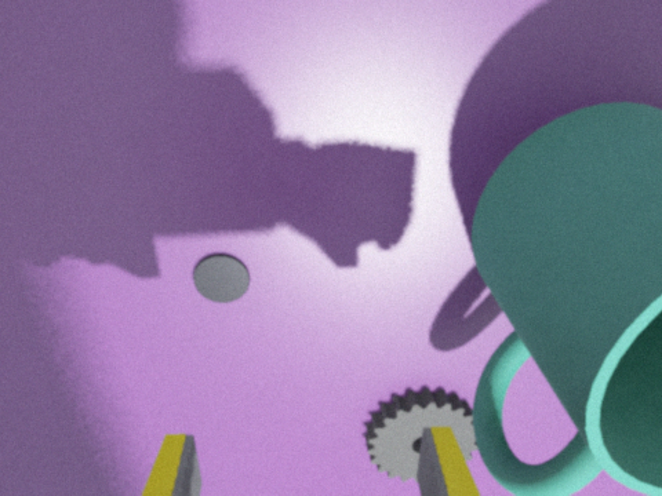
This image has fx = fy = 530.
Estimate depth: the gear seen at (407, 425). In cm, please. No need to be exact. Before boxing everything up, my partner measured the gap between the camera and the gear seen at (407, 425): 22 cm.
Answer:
22 cm
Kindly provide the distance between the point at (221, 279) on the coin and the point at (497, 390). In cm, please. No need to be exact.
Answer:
10 cm
